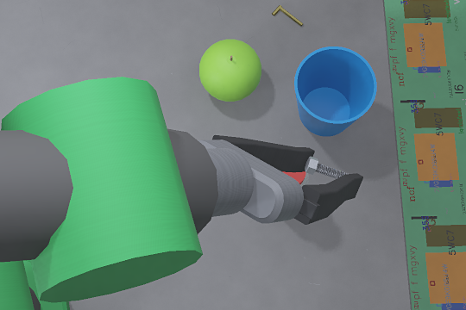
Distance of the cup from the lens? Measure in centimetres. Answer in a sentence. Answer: The cup sits about 113.8cm away.
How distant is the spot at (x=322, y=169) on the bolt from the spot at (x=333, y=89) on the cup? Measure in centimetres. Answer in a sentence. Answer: I get 32.9cm.
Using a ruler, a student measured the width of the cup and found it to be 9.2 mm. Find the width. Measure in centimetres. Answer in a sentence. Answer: 9.2 mm can't be right. It looks like about 9.2cm.
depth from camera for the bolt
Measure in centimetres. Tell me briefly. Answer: Roughly 82.2cm.
